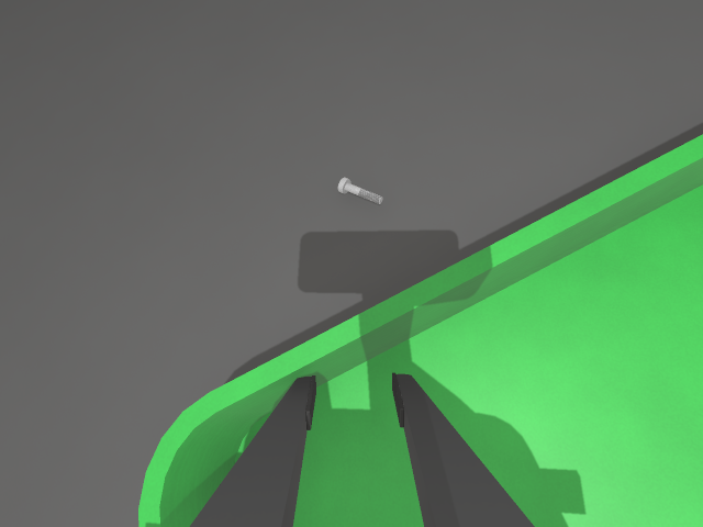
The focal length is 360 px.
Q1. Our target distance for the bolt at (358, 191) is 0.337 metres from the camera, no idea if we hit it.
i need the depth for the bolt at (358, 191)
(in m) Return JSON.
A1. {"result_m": 0.175}

